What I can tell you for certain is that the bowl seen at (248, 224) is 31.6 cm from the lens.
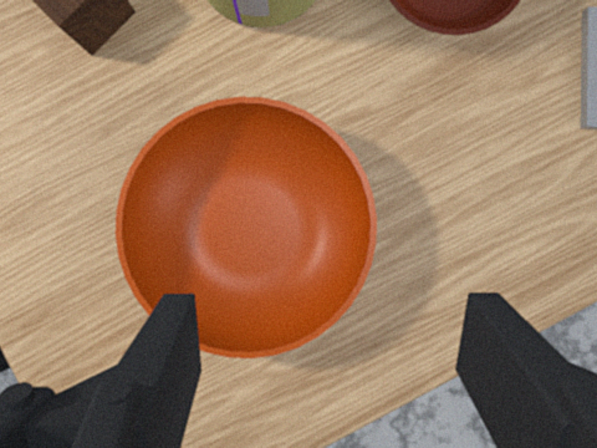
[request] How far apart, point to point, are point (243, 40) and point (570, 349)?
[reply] approx. 149.3 cm
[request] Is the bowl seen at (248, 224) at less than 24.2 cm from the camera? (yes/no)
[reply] no
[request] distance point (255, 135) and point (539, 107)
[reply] approx. 20.9 cm
